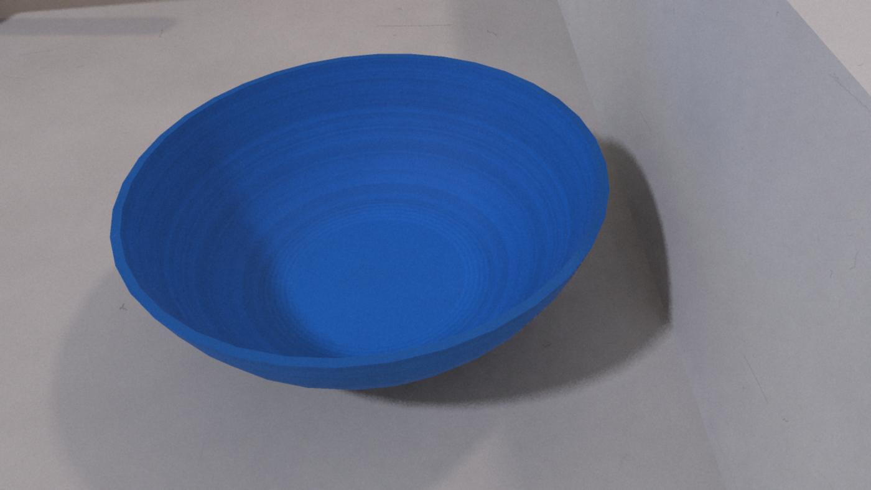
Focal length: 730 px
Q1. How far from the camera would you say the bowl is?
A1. 293 mm

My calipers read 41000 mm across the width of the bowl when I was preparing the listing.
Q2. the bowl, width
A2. It looks closer to 148 mm, so I'd double-check that 41000 mm.

